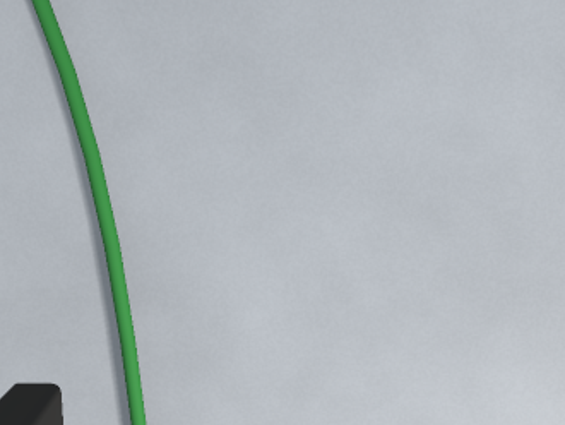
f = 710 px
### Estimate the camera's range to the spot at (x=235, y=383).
The distance from the camera to the spot at (x=235, y=383) is 17.3 cm.

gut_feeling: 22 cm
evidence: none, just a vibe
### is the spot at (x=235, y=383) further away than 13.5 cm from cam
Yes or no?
yes

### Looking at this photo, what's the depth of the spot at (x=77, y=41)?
The spot at (x=77, y=41) sits 15.5 cm from the camera.

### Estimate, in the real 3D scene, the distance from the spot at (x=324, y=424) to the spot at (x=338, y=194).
The Euclidean distance from the spot at (x=324, y=424) to the spot at (x=338, y=194) measures 5.7 cm.

